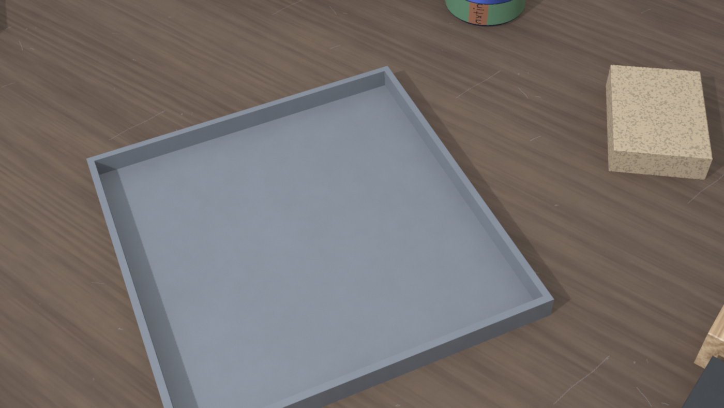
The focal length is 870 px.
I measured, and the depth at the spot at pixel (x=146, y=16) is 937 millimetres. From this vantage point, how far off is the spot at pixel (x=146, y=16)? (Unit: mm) 937 millimetres.
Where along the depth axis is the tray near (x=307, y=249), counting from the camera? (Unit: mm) 714 millimetres.
